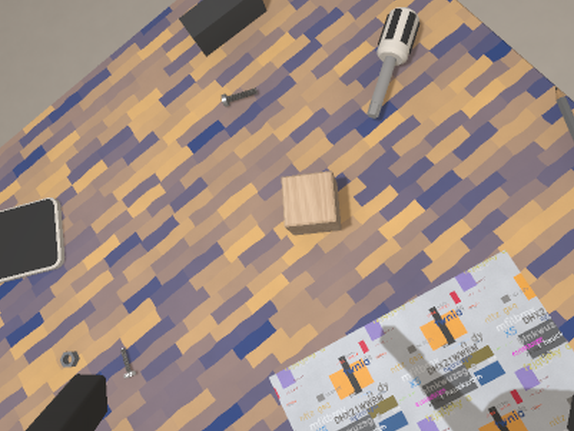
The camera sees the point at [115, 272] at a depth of 41.4 cm.
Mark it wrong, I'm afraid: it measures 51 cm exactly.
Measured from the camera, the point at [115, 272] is 51 cm away.
